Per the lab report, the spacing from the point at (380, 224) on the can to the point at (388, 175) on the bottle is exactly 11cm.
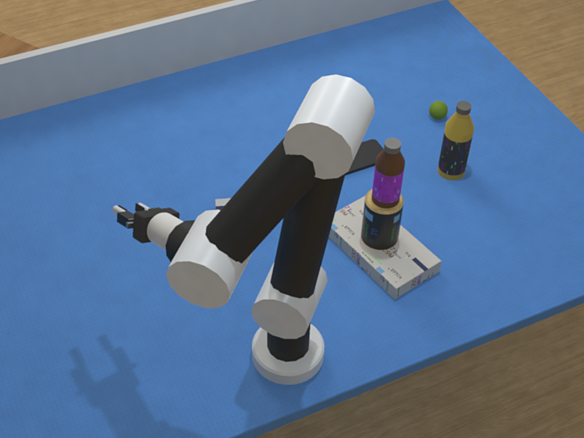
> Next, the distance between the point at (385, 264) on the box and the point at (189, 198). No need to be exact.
The 3D distance between the point at (385, 264) on the box and the point at (189, 198) comes to 41cm.
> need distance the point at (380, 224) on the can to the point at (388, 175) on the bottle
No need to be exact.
Measured point to point, the point at (380, 224) on the can and the point at (388, 175) on the bottle are 11cm apart.
